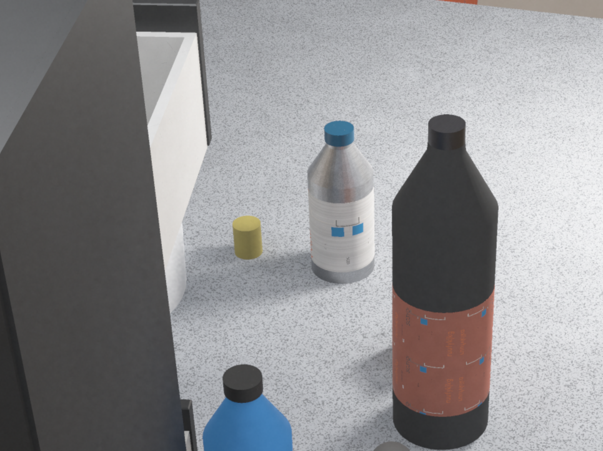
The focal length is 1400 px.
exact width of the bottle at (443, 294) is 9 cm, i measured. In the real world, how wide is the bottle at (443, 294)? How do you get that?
Actual size: about 9.0 cm (as stated)
So the width is 9.0 cm.
